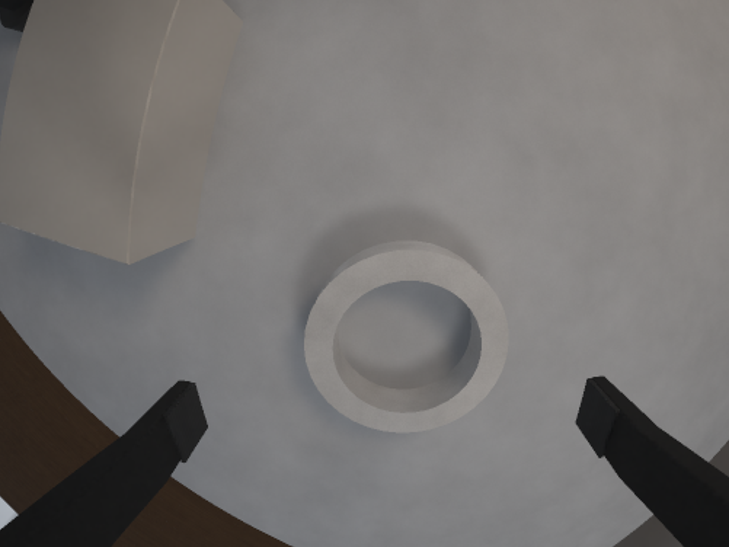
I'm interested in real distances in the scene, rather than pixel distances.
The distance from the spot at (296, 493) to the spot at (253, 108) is 26 cm.
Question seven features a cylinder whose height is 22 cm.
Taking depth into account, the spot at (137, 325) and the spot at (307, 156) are 16 cm apart.
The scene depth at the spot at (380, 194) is 18 cm.
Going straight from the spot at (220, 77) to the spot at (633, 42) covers 24 cm.
